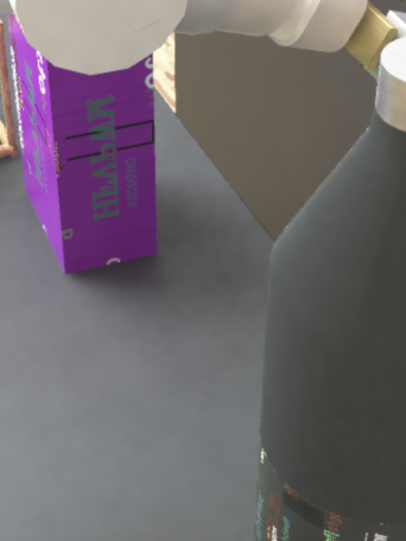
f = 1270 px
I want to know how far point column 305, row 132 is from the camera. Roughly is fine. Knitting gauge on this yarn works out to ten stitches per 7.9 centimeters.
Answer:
approx. 141 centimeters
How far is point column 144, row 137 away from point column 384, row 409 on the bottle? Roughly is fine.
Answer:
approx. 37 centimeters
